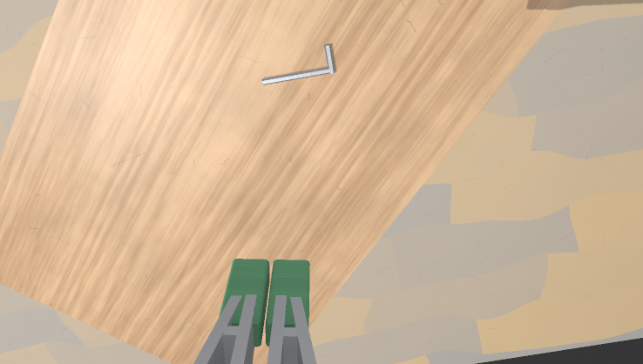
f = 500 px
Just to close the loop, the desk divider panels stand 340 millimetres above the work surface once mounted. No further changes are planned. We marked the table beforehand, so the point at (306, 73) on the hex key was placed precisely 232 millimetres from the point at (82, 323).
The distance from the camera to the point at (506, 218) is 299 millimetres.
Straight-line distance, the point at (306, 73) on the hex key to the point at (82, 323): 232 millimetres.
